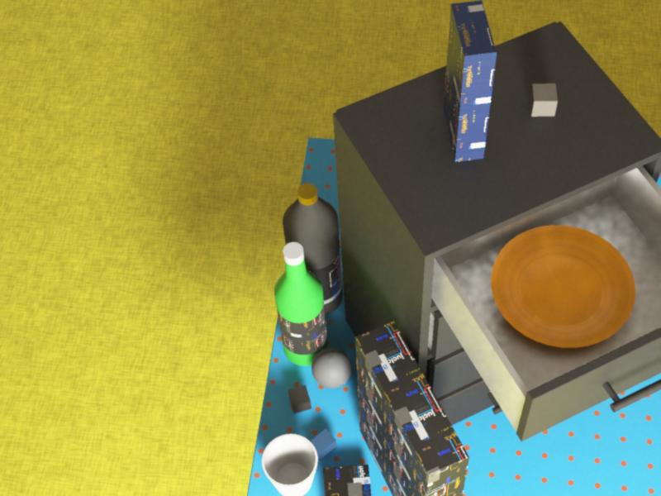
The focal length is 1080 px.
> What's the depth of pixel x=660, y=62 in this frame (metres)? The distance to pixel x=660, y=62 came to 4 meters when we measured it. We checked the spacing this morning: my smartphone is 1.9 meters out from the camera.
4 meters
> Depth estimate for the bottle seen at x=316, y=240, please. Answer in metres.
2.26 meters
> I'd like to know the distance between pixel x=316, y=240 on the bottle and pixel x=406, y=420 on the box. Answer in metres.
0.5 meters
